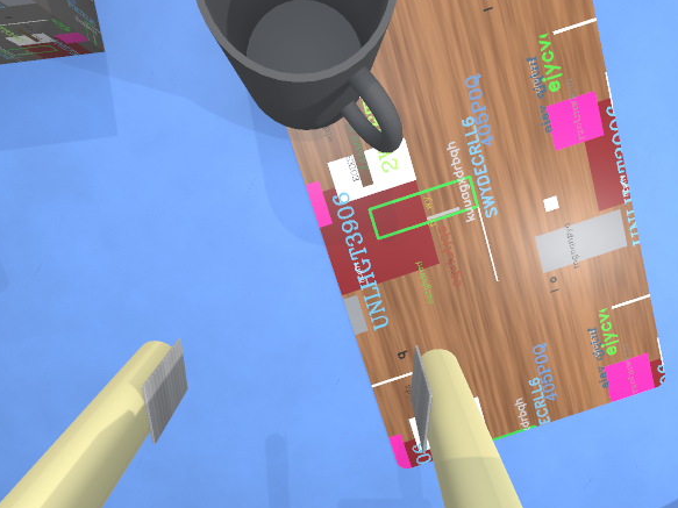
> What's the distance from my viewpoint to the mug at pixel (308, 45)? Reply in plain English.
The z-distance from the camera to the mug at pixel (308, 45) is 9.8 inches.
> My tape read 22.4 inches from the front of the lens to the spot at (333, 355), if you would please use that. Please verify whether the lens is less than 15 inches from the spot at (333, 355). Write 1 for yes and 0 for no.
0
